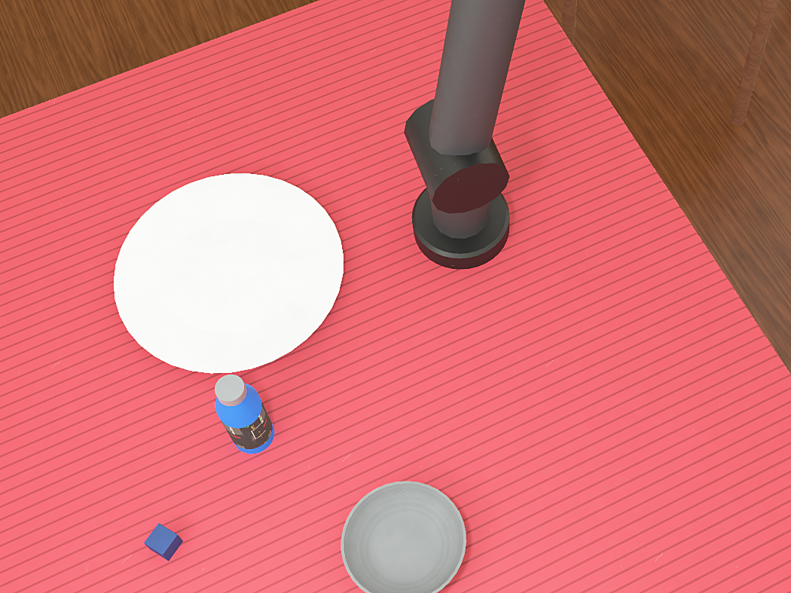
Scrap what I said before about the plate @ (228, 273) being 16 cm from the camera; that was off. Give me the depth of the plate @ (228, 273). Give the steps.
Physical size: about 26.7 cm
Opposite edges: (118, 309), (338, 236)
Size in pixels = sqrt((338 - 118)^2 + (309 - 236)^2) = 232 px
Focal length: about 1210 px
Distance = focal length * physical size / size in pixels = 1210 * 26.7 / 232 = 139.3 cm
